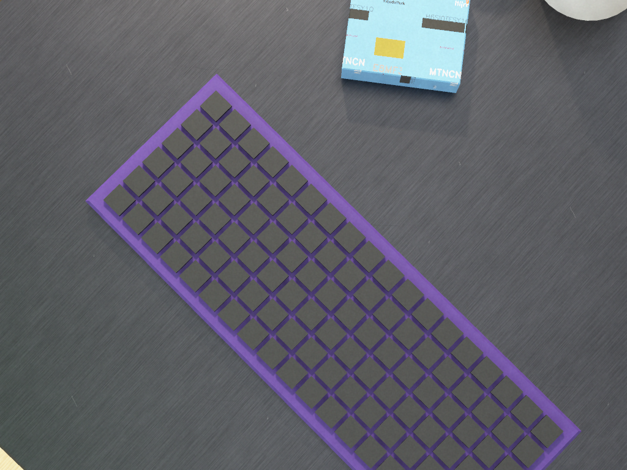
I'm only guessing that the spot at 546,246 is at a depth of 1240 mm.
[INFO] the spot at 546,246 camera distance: 899 mm
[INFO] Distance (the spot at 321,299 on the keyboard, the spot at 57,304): 188 mm
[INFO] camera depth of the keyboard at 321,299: 877 mm
